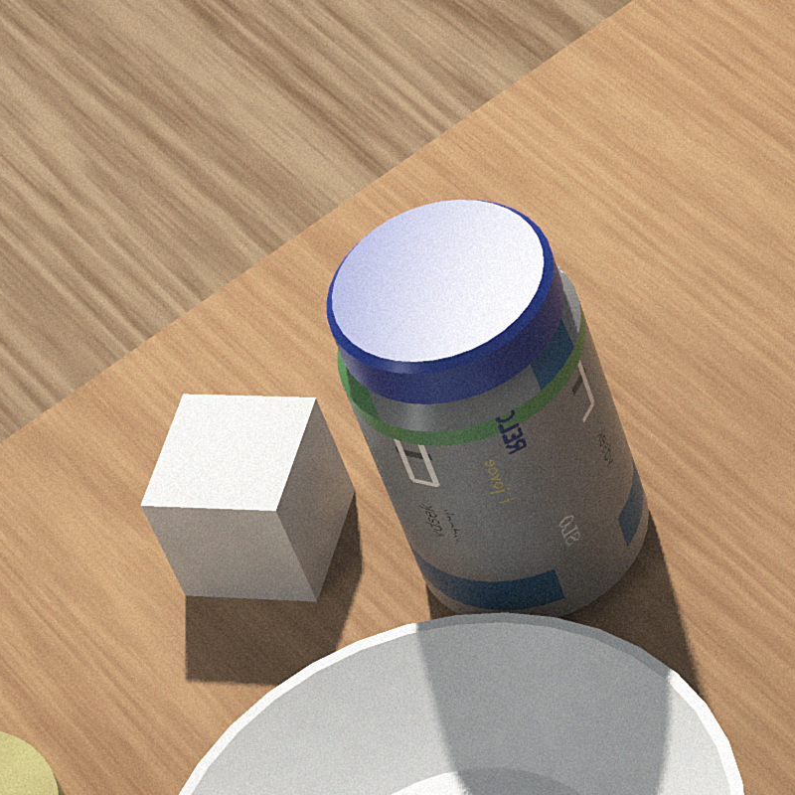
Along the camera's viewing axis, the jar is 89 centimeters out.
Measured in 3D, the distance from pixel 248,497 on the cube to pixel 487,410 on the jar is 9 centimeters.
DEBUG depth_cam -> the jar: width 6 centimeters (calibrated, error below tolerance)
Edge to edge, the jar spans 6 centimeters.
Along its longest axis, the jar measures 11 centimeters.
